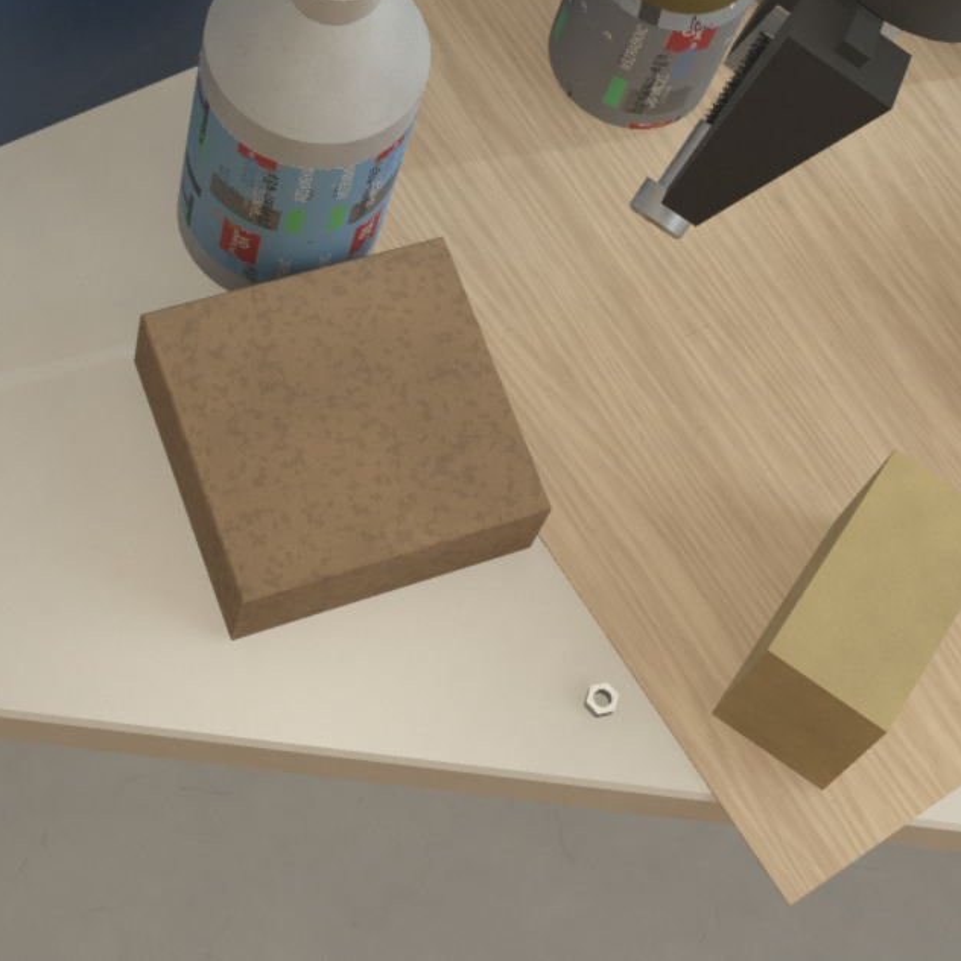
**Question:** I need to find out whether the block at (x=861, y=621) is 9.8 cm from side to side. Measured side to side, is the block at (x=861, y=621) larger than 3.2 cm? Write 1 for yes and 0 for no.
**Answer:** 1

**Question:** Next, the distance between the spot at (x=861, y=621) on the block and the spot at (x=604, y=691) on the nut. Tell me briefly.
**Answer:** Around 9.4 cm, point to point.

